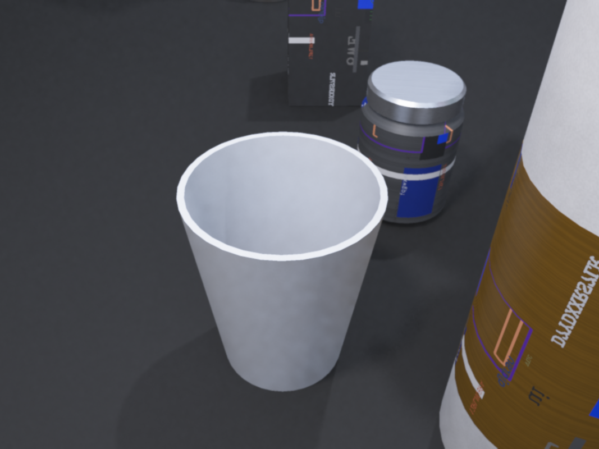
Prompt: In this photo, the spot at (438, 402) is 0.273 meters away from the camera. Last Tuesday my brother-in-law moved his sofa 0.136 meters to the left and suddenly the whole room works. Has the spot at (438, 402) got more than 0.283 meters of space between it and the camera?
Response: No

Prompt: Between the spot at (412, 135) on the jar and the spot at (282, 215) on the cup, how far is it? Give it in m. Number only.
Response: 0.09

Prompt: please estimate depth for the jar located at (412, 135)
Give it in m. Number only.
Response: 0.322

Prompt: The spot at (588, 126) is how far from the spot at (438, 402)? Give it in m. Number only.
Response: 0.171

